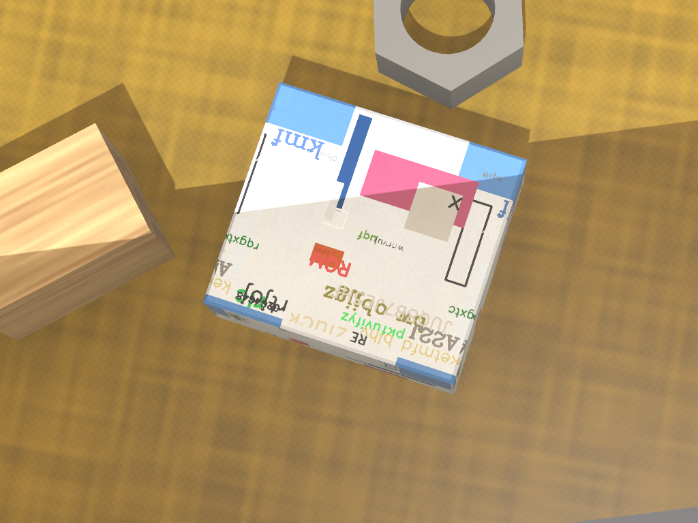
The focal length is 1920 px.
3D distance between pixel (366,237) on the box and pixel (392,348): 29 mm
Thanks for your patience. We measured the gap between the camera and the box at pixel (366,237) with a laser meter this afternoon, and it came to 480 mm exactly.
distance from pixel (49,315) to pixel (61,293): 18 mm
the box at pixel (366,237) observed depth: 480 mm
